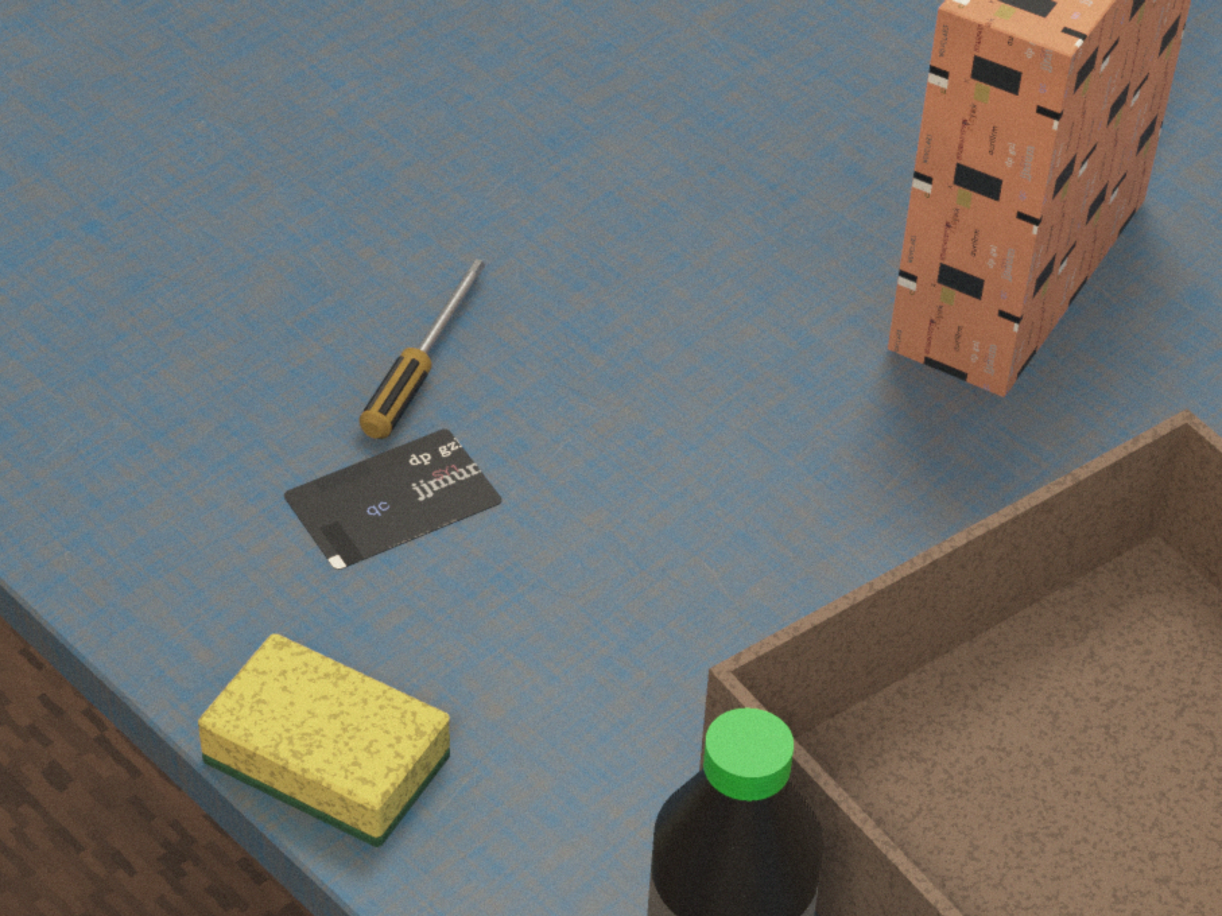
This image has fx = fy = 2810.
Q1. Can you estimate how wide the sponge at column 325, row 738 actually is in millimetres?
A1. About 62 mm

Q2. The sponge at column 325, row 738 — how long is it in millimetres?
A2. About 94 mm

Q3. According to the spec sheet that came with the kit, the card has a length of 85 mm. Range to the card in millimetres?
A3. About 1284 mm

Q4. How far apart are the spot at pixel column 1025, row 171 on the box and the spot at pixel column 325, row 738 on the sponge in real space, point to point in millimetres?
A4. About 396 mm

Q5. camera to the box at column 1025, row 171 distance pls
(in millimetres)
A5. About 1235 mm

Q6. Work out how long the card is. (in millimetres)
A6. 85 mm

